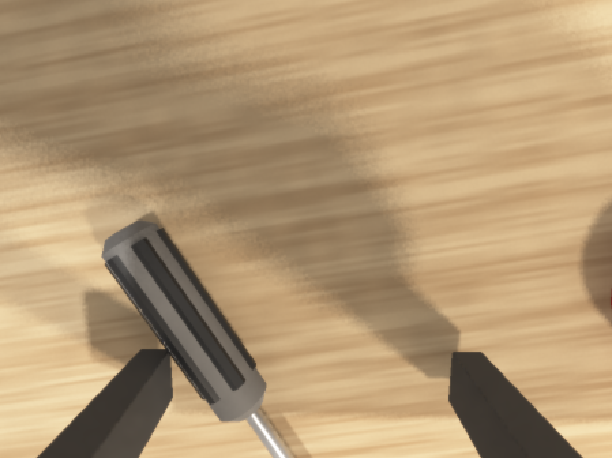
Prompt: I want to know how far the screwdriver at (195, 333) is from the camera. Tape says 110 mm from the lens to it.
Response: 110 mm.

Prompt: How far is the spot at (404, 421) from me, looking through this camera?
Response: ~132 mm.

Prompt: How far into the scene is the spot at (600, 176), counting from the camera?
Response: ~117 mm.

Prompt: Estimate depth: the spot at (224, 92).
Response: ~115 mm.

